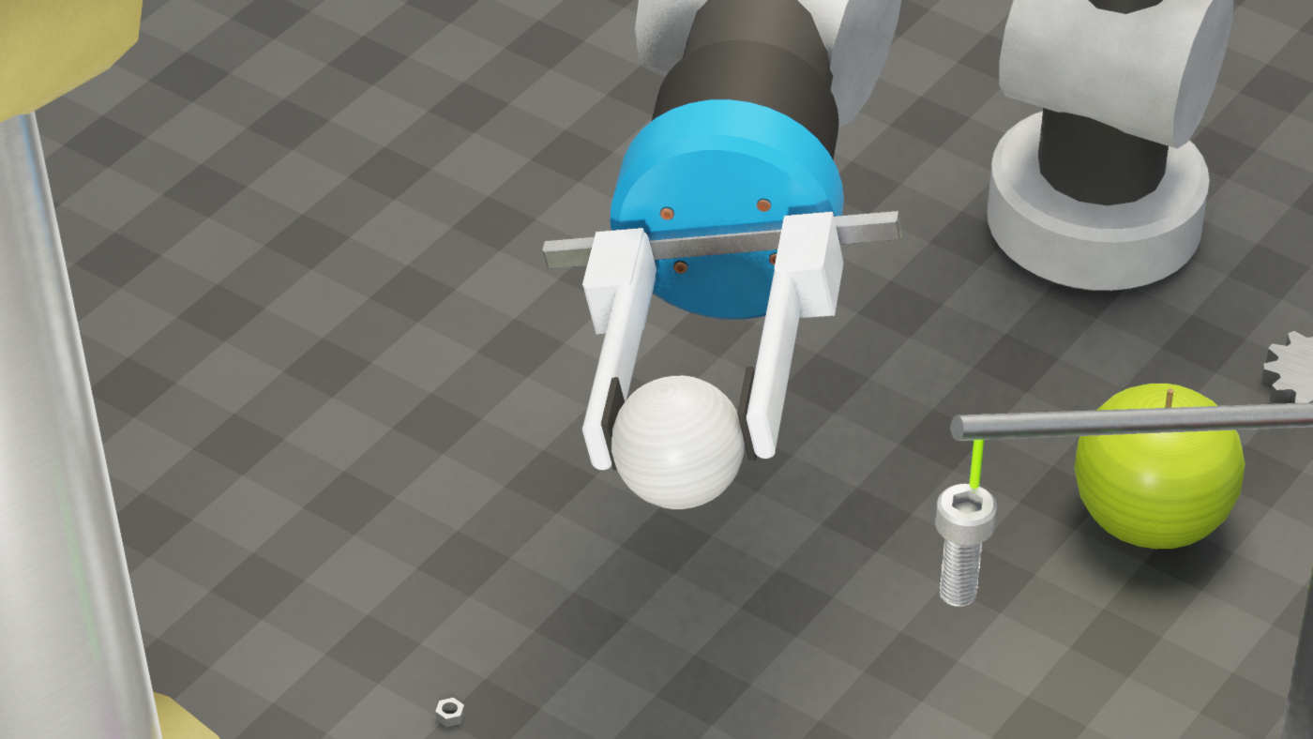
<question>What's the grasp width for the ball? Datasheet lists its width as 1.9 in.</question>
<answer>1.9 in.</answer>
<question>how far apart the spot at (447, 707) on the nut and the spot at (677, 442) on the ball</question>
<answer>13.3 in.</answer>
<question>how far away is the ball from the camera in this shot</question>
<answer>55.8 in.</answer>
